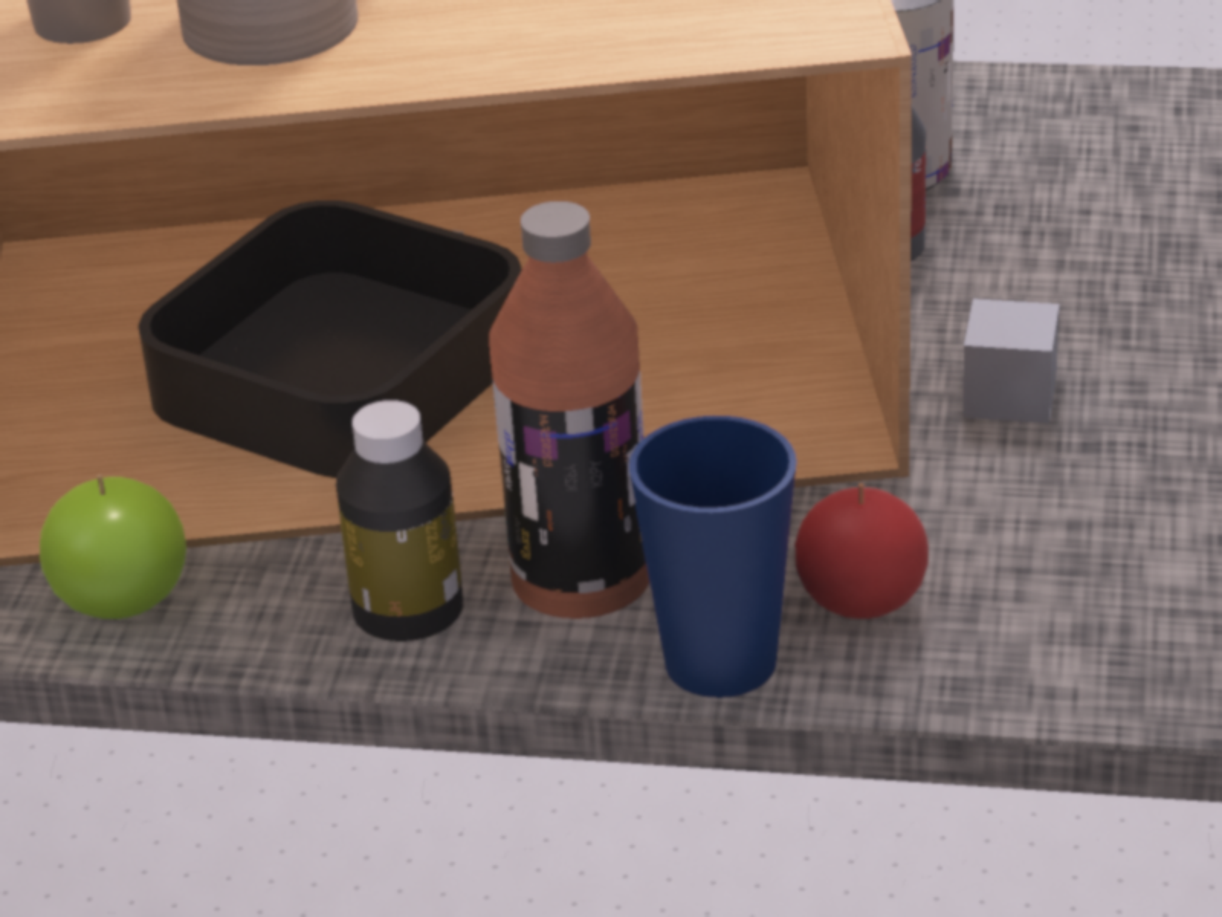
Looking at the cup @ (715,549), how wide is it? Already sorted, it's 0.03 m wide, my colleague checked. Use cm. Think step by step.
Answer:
Real span = 3.0 cm (given)
No estimate is needed, so the answer is 3.0 cm.
